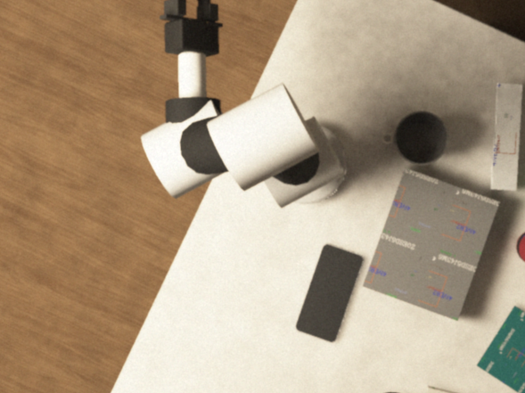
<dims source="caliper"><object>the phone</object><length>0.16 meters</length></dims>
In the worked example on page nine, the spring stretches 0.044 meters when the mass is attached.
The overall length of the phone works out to 0.16 meters.
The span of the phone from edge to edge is 0.08 meters.
